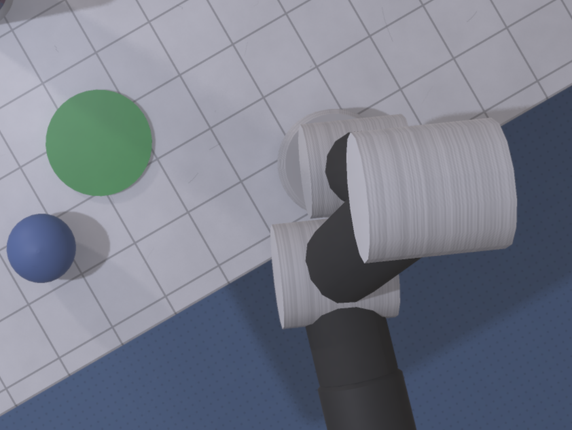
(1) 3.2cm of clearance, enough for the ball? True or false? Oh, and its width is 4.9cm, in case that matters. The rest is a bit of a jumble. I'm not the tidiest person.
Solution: false
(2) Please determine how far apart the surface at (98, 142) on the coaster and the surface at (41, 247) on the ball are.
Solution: 9.6cm
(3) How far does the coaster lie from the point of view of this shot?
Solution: 96.1cm
